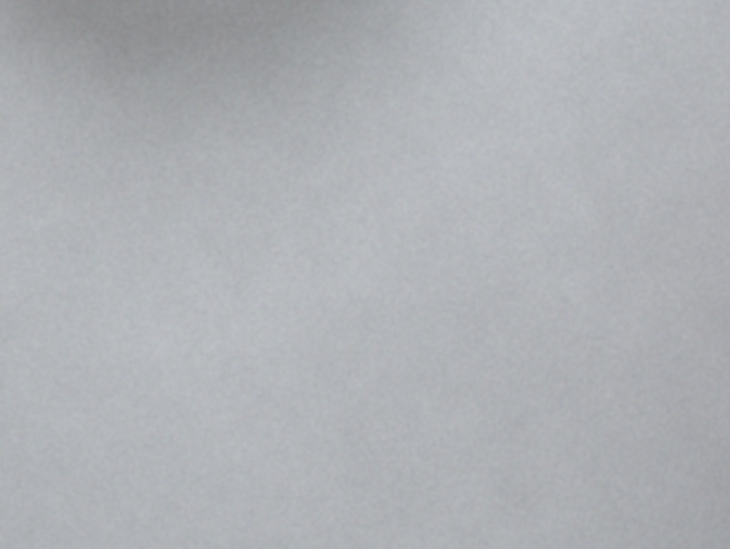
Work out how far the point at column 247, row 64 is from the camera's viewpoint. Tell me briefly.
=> 20.8 centimetres, roughly.
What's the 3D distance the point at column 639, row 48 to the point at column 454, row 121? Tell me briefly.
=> It's about 4.7 centimetres.
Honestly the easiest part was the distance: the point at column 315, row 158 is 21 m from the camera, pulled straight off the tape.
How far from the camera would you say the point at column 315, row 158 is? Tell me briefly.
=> I think there's been a mix-up: it looks like 21.1 centimetres, not 21 m.
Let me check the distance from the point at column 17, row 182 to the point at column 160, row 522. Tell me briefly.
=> The distance is about 10.2 centimetres.
